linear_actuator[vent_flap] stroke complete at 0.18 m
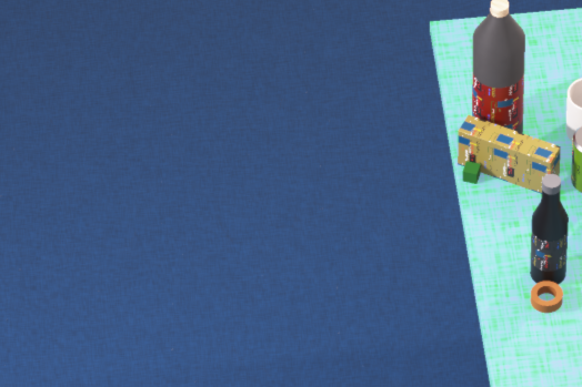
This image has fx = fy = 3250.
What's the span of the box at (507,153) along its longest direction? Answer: Approximately 0.18 m
